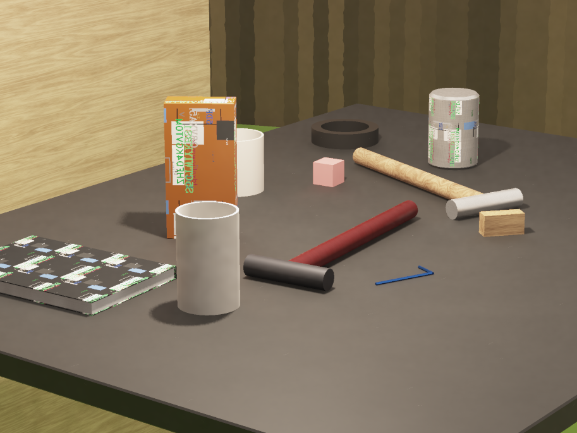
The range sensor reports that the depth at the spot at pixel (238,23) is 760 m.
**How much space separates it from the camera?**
Roughly 5.67 m. The 760 m figure must have the wrong number or unit.

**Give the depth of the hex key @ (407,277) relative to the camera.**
2.01 m

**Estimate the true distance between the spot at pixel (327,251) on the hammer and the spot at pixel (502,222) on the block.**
0.26 m

